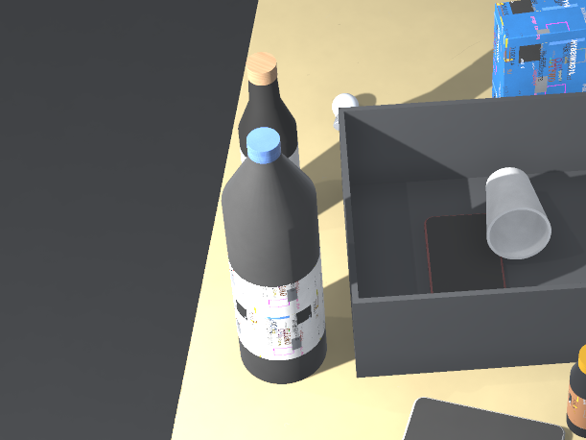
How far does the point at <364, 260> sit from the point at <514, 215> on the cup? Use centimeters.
17 centimetres
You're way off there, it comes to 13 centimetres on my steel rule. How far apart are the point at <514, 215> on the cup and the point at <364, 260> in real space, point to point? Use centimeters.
13 centimetres
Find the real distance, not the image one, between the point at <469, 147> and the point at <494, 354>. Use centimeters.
20 centimetres
